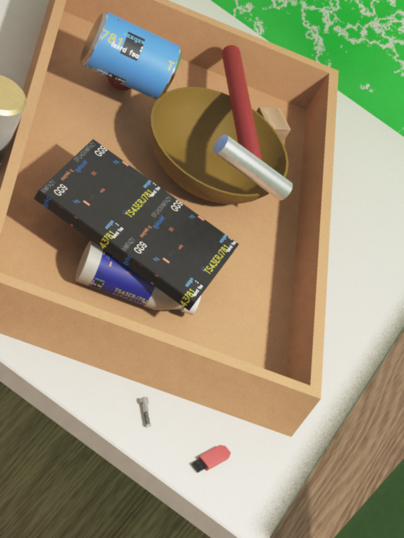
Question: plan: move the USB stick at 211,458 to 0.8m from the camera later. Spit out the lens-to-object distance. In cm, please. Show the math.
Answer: Real span: about 1.8 cm
Opposite edges: (207, 451), (215, 466)
Apparent span = sqrt((215 - 207)^2 + (466 - 451)^2) = 17 px
Focal length: about 1530 px
Distance = focal length * real span / apparent span = 1530 * 1.8 / 17 = 162.0 cm
